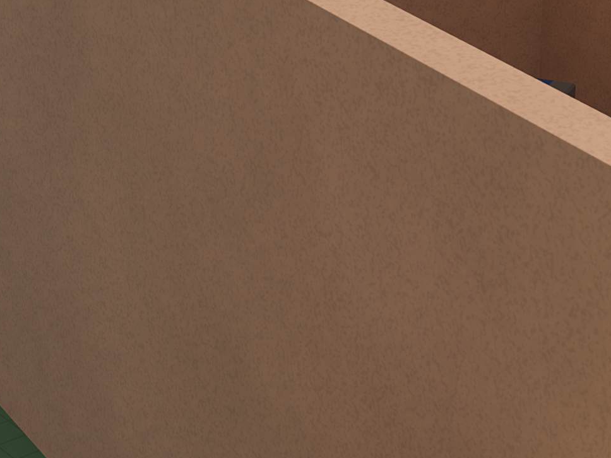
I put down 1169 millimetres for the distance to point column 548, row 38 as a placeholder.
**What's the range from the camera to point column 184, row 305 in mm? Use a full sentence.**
Seen from the camera, point column 184, row 305 lies at a depth of 447 millimetres.

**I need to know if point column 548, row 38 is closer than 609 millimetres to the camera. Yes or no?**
no

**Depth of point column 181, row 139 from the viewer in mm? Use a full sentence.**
The depth of point column 181, row 139 is 429 millimetres.

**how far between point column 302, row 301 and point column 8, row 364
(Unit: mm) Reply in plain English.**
Straight-line distance, point column 302, row 301 to point column 8, row 364: 188 millimetres.

